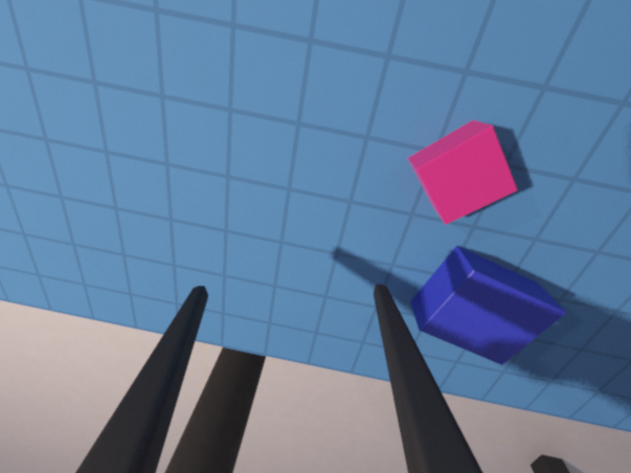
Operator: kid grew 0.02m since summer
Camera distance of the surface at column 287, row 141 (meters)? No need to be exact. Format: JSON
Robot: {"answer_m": 0.17}
